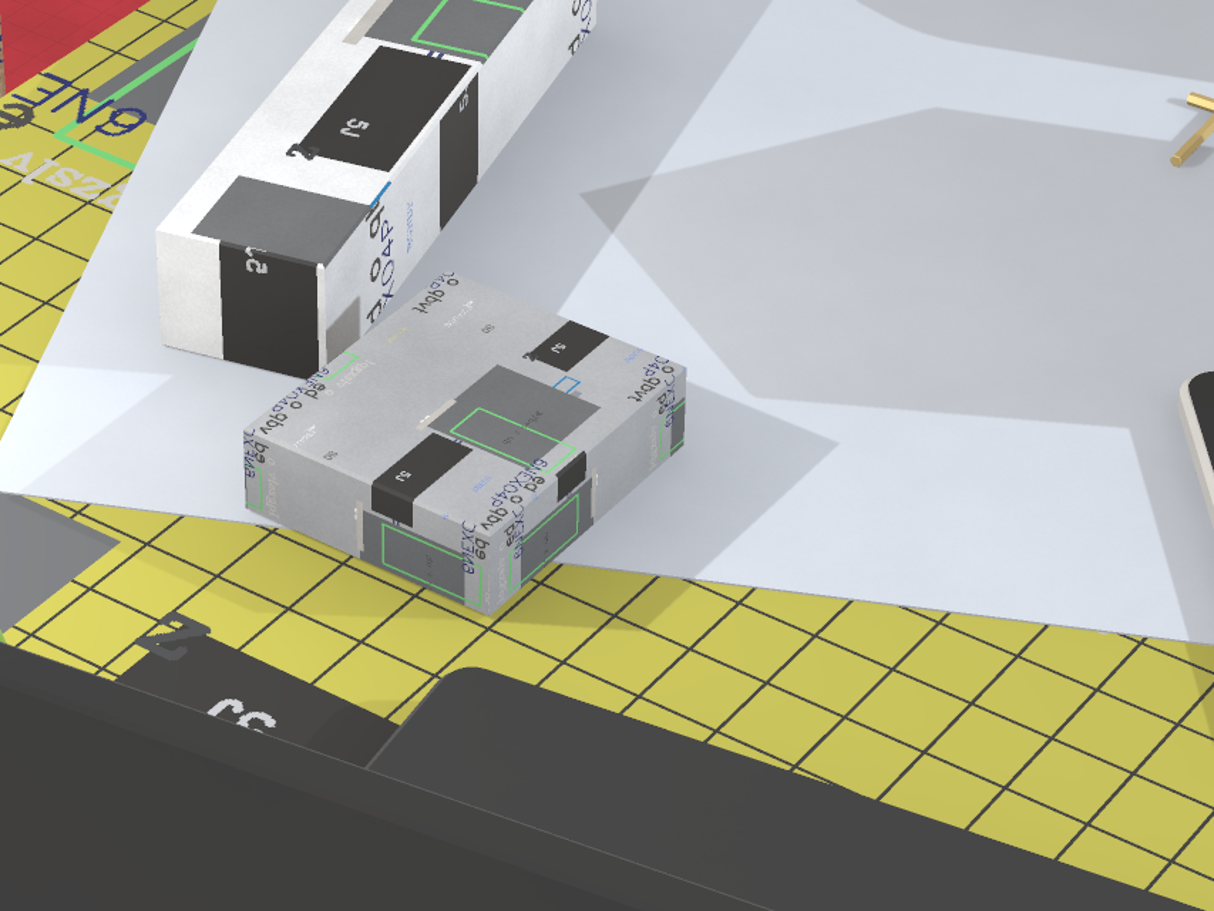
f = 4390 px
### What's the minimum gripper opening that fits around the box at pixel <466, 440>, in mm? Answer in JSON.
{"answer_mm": 79}

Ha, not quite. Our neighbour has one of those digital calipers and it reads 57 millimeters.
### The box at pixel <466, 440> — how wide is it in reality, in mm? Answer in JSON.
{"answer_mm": 57}

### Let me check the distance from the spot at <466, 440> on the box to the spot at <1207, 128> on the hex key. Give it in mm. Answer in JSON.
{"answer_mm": 194}

